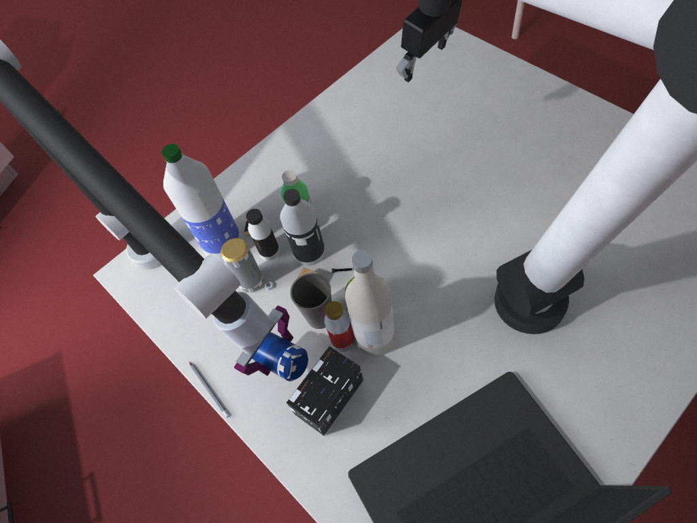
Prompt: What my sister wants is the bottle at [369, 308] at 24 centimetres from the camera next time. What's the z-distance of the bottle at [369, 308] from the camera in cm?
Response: 88.9

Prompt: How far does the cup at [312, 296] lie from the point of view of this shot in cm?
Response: 109.1

